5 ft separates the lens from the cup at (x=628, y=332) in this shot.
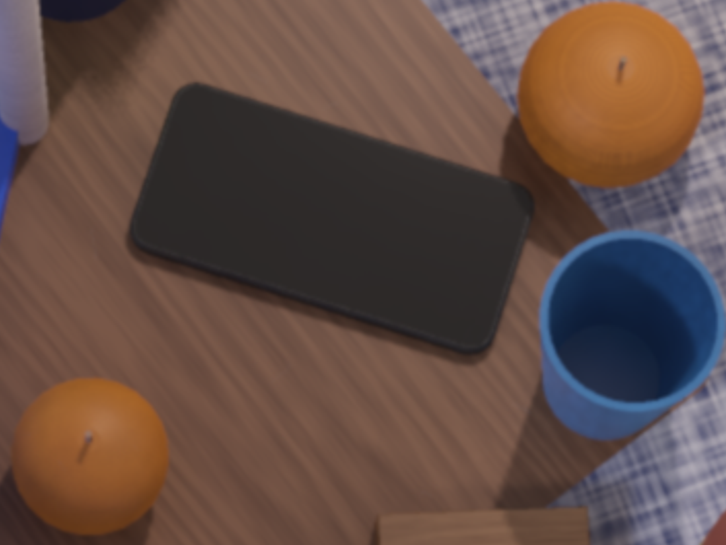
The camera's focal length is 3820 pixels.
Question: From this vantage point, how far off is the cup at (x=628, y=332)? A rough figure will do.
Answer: 5 ft

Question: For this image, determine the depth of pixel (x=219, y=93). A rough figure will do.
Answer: 5 ft

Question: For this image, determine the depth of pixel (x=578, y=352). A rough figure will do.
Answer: 5 ft

